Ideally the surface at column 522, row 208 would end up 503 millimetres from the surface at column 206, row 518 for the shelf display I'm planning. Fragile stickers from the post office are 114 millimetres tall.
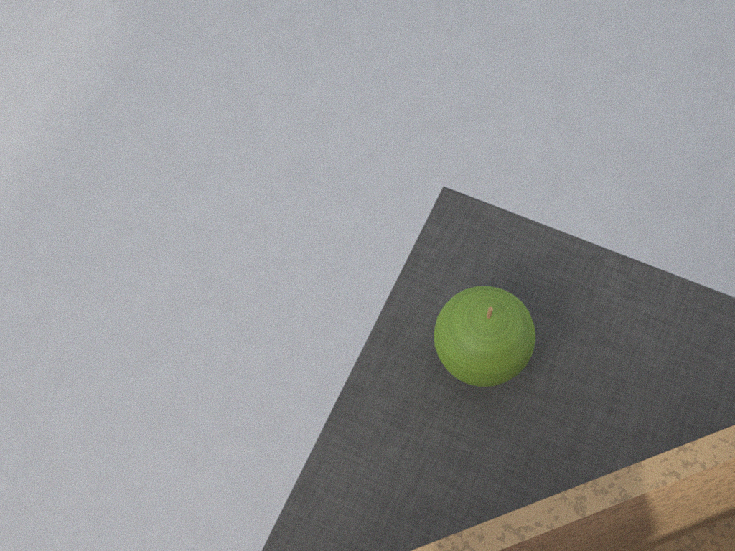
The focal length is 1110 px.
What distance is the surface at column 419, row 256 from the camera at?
It's about 721 millimetres away.
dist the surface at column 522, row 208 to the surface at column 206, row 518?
roughly 597 millimetres
